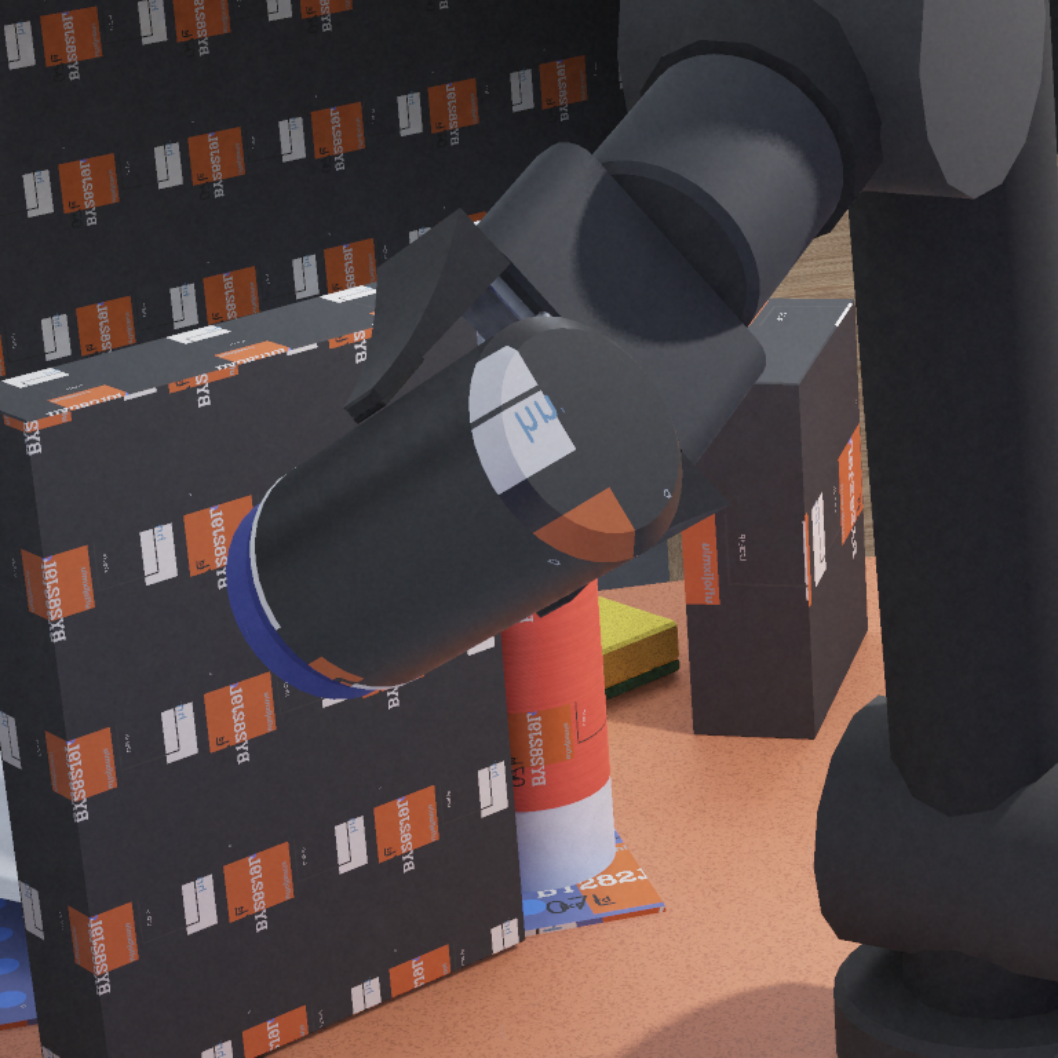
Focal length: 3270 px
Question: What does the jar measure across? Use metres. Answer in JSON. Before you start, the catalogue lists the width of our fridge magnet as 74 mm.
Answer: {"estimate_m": 0.069}

